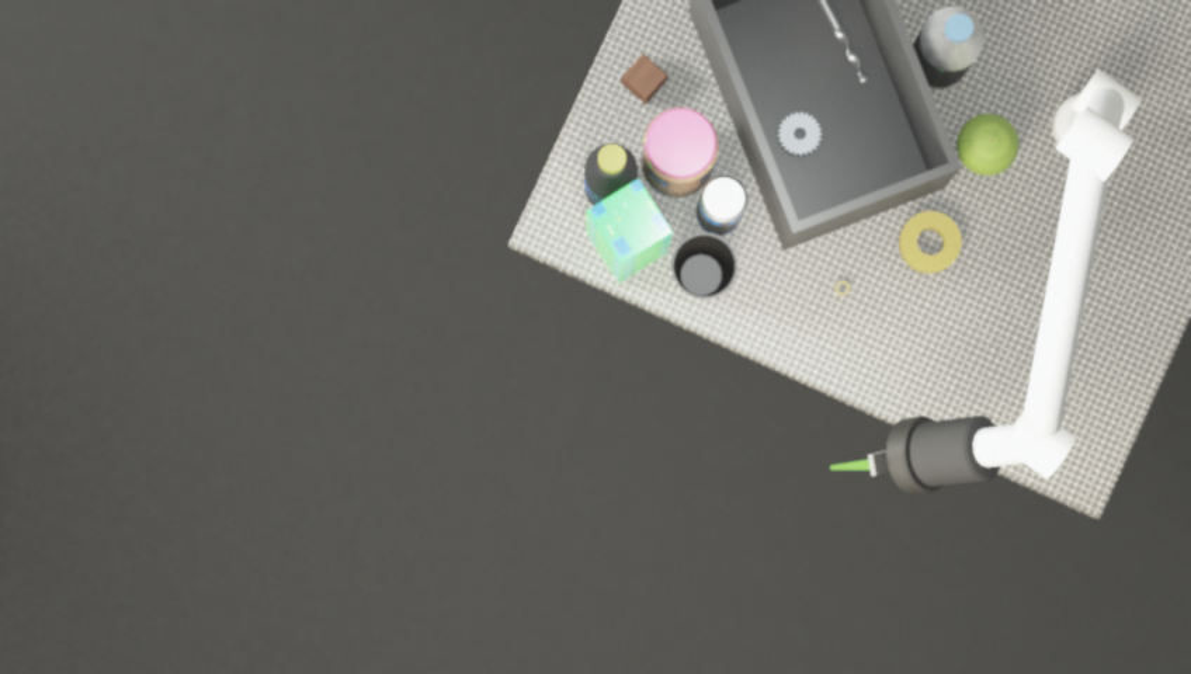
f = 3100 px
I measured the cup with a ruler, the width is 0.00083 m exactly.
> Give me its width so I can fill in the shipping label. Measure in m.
That 0.00083 m doesn't fit this picture. I'd estimate 0.08 m.
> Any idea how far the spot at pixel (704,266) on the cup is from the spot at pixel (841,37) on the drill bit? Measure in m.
0.31 m
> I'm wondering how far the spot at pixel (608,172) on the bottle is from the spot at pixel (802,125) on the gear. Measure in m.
0.32 m
